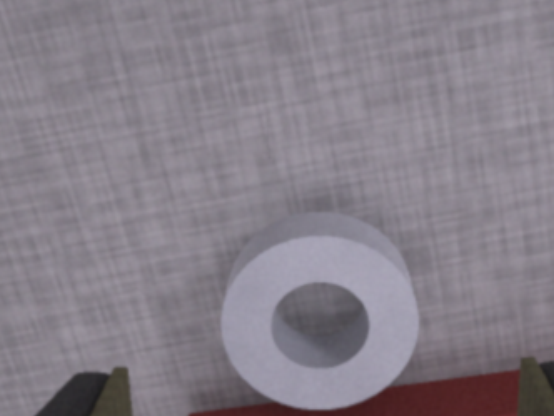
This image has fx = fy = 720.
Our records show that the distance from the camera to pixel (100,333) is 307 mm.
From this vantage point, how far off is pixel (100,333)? 307 mm
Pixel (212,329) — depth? about 304 mm
